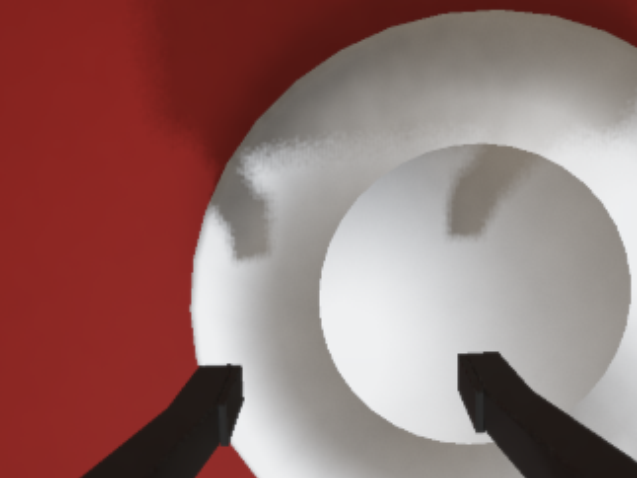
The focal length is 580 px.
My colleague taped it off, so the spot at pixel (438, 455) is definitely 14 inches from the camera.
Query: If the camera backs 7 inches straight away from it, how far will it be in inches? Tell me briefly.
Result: Going by the figure you gave, it's 21 inches.
